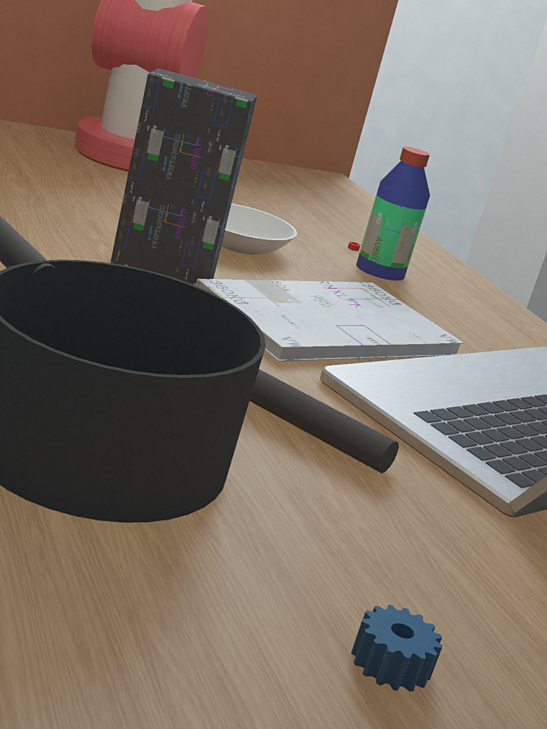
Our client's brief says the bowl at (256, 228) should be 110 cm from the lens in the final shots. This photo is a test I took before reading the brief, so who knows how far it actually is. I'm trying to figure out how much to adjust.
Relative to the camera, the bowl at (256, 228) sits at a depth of 120.1 cm.
